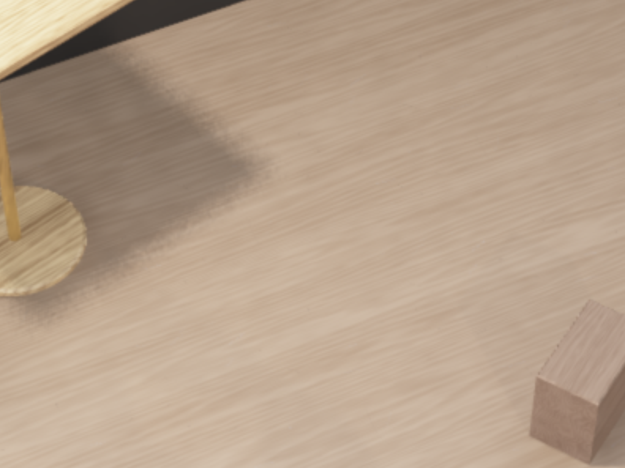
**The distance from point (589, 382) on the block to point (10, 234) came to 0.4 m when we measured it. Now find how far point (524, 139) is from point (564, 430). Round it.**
0.3 m

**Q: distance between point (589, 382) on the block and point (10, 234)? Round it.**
It comes to 0.4 m.

